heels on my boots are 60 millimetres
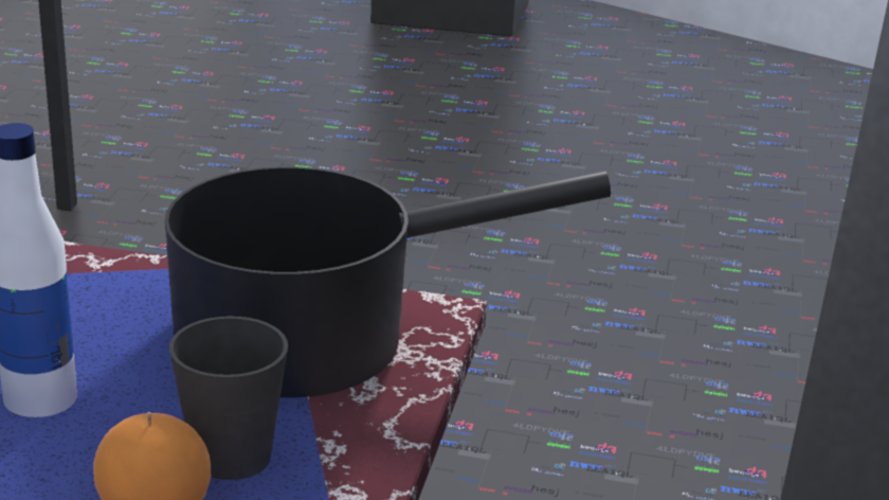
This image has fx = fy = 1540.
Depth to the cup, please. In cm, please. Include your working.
True size ~ 12.2 cm
Endpoints: (228, 317), (228, 479)
Apparent size = 479 - 317 = 162 px
Distance from the camera = focal length * true size / apparent size = 1540 * 12.2 / 162 = 116.0 cm
